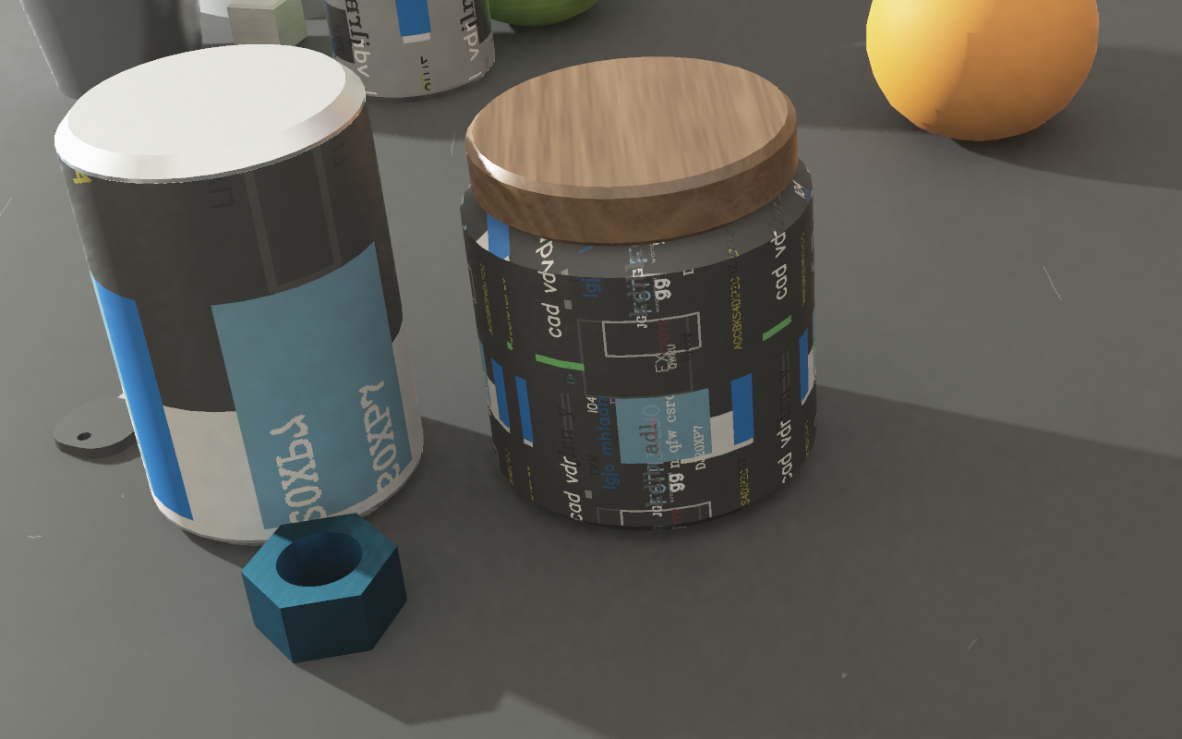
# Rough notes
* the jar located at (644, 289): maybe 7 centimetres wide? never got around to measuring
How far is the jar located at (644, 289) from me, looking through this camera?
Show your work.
Physical size ≈ 8.3 cm
Edge pixels: (476, 317), (813, 269)
Size in the image = √((813 − 476)² + (317 − 269)²) = 340 px
Focal length ≈ 1670 px
Distance from the camera = focal length × physical size ÷ size in the image = 1670 × 8.3 ÷ 340 = 40.8 cm
